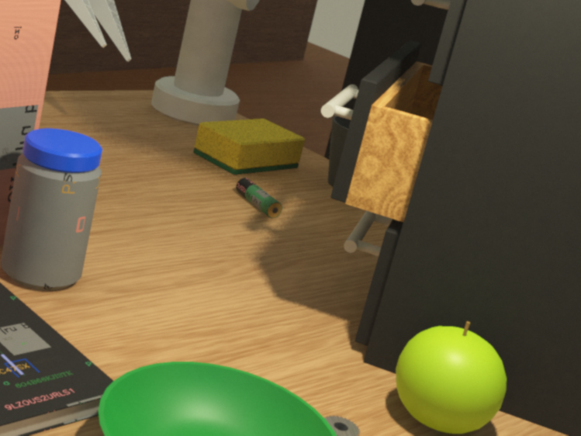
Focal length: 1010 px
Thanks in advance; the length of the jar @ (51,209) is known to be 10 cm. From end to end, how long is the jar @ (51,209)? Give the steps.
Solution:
Real span = 10.0 cm (given)
Answer: 10.0 cm
